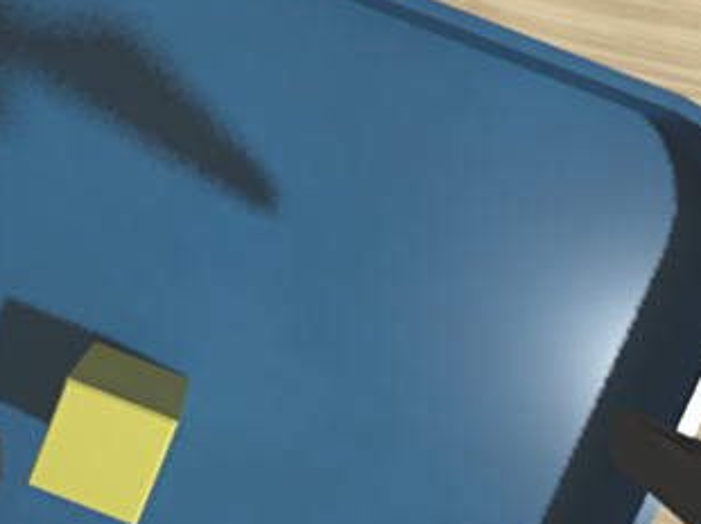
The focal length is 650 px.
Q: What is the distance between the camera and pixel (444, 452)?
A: 20.5 cm
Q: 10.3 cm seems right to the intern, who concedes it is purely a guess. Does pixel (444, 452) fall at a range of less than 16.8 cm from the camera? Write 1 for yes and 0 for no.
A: 0
